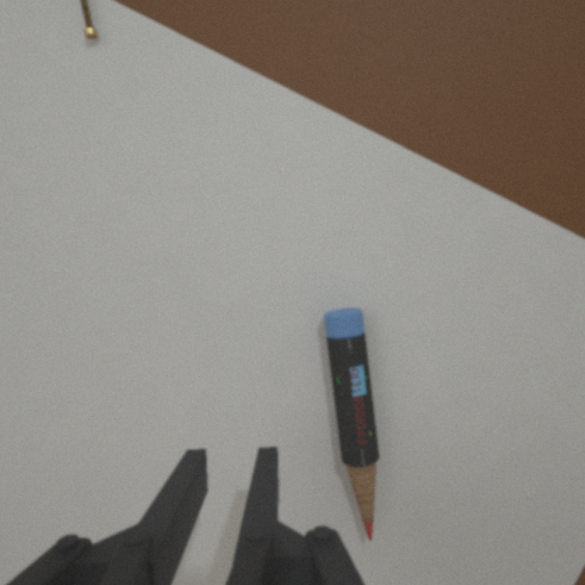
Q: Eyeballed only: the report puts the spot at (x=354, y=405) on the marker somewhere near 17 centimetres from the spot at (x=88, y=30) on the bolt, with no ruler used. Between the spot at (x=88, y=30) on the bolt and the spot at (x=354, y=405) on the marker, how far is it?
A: About 19.7 centimetres.
